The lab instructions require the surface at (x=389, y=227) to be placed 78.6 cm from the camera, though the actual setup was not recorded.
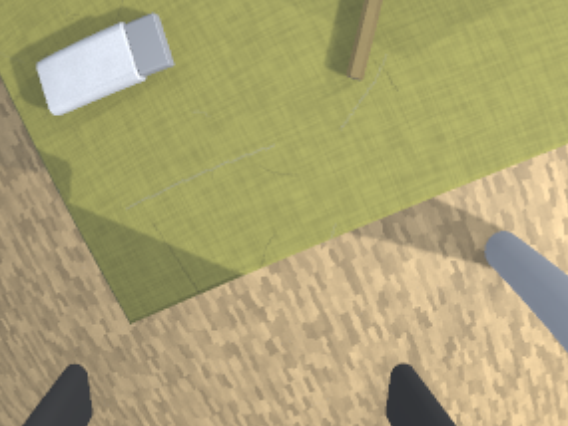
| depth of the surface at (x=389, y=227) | 108.4 cm |
